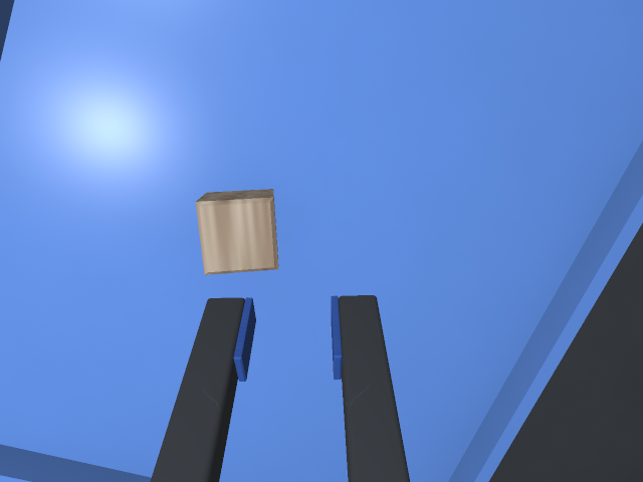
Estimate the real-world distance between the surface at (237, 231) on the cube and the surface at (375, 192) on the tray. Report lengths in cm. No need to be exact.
Roughly 6 centimetres.

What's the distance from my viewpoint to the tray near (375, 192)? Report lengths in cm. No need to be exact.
Roughly 16 centimetres.

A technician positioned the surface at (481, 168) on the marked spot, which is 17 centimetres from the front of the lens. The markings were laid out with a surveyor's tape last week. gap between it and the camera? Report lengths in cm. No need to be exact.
17 centimetres.

